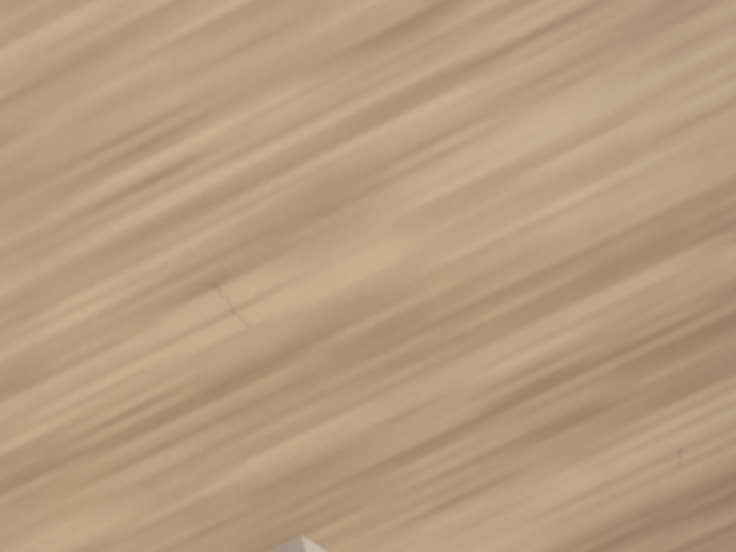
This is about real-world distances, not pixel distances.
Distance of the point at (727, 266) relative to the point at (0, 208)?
Around 12.2 cm.
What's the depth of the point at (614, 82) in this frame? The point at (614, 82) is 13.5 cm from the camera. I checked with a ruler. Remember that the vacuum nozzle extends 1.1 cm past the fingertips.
13.5 cm.
